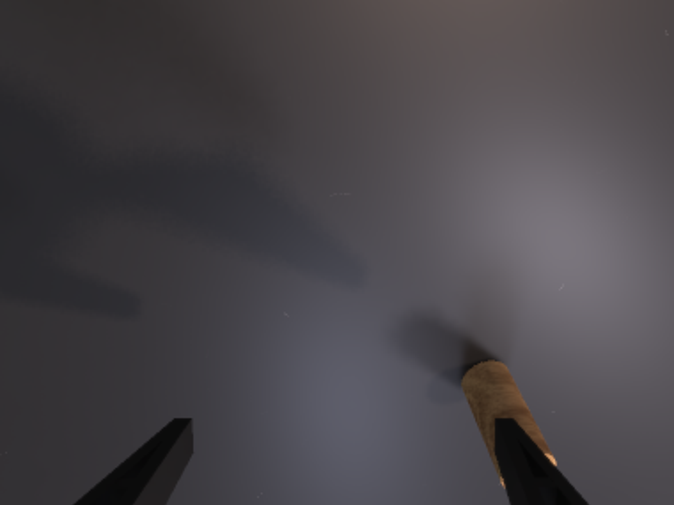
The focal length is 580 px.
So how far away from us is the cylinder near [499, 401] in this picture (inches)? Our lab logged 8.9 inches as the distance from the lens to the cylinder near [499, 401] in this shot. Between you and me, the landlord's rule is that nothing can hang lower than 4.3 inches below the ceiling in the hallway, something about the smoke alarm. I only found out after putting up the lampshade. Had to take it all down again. 8.9 inches
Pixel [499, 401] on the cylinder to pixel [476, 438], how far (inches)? around 2.1 inches
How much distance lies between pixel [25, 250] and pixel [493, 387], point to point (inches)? around 6.7 inches
